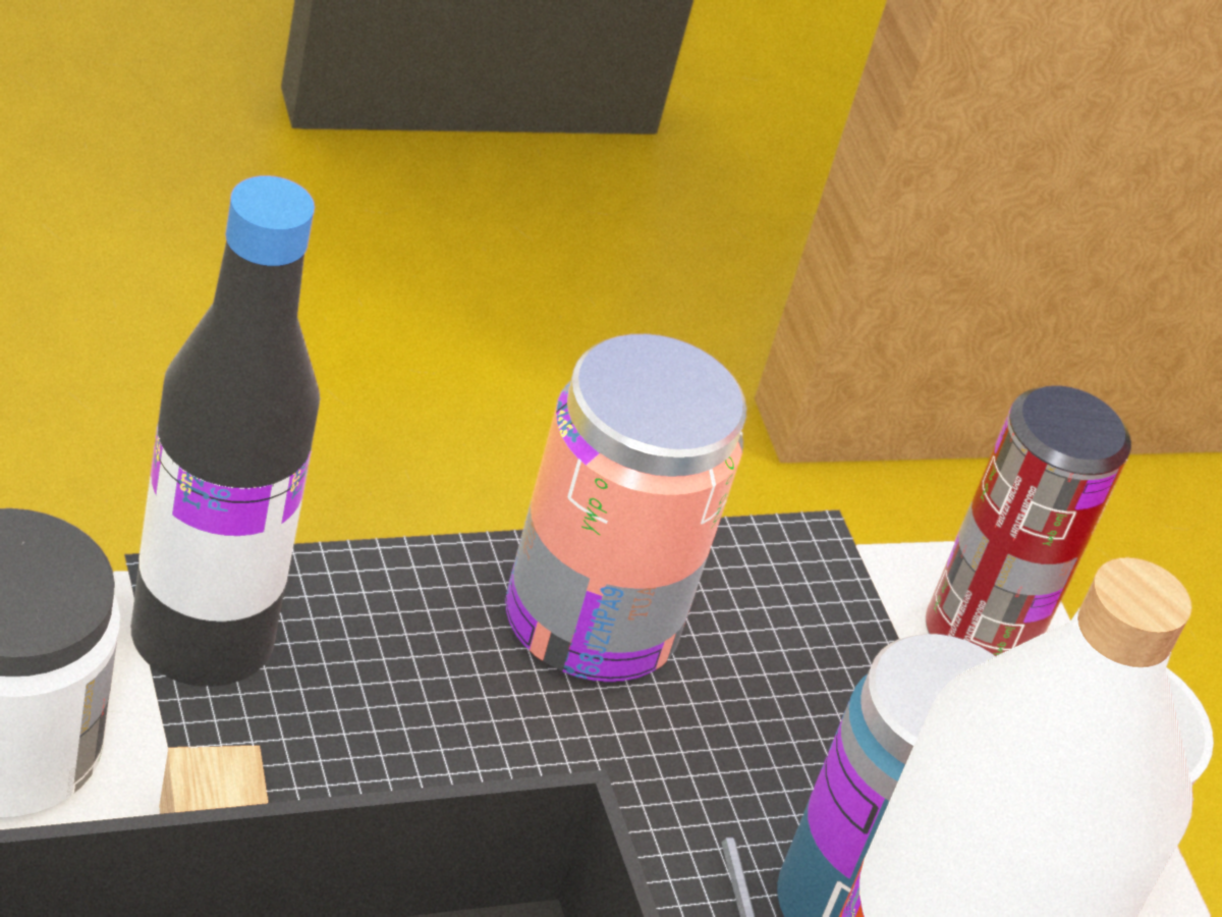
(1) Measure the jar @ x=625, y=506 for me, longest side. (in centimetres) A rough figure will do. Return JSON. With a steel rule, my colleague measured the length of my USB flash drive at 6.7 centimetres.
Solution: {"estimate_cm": 15}
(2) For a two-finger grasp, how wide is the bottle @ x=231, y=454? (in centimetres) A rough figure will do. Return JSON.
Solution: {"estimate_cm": 6}
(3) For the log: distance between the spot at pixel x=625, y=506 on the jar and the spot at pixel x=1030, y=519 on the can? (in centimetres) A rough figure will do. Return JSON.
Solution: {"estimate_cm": 18}
